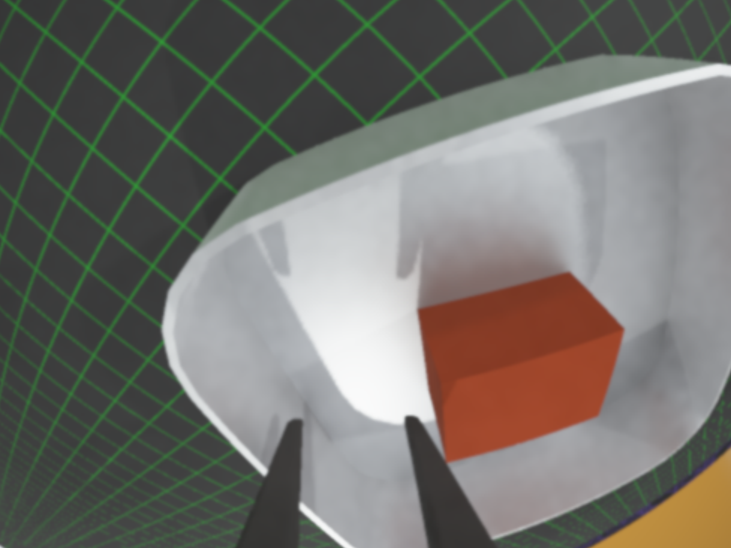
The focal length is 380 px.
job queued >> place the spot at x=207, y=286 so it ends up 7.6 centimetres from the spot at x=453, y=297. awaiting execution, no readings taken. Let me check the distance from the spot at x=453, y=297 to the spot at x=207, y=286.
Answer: Approximately 8.8 centimetres
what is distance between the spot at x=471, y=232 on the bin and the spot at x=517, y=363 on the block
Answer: Approximately 4.8 centimetres
